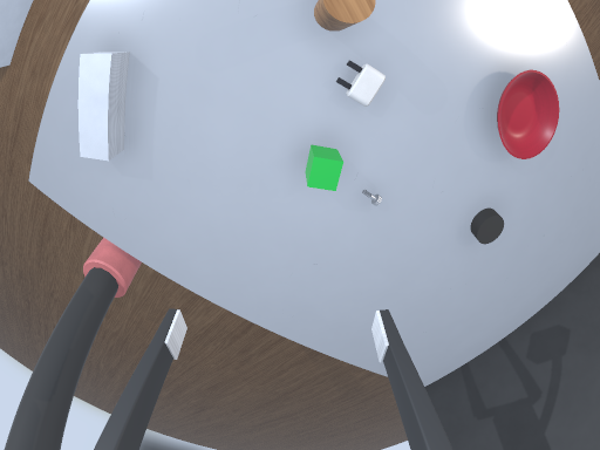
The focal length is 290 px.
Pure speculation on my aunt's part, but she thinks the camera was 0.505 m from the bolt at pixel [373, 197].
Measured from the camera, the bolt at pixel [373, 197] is 0.353 m away.
